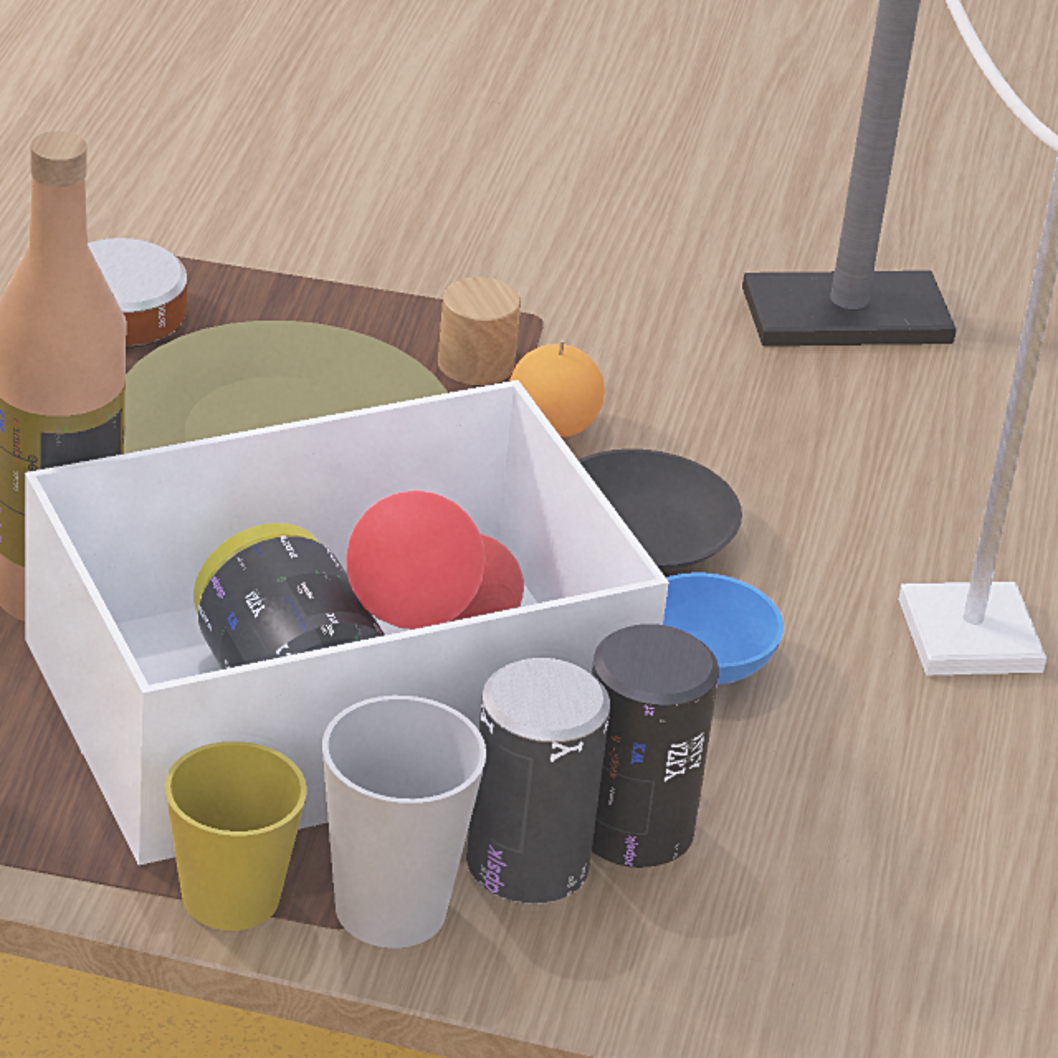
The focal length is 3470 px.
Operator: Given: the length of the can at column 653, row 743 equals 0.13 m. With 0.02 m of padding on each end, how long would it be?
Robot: That comes to 0.17 m.
